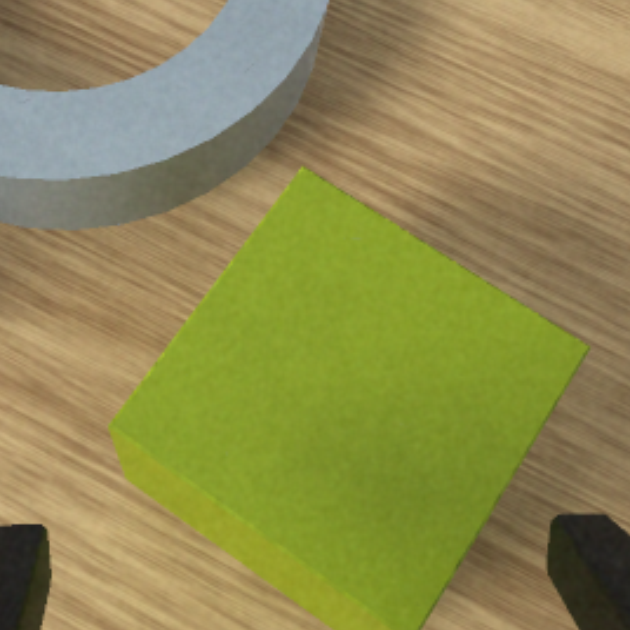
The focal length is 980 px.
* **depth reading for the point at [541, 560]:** 19.3 cm
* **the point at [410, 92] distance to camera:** 22.2 cm
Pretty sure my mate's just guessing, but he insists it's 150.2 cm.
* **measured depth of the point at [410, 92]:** 22.2 cm
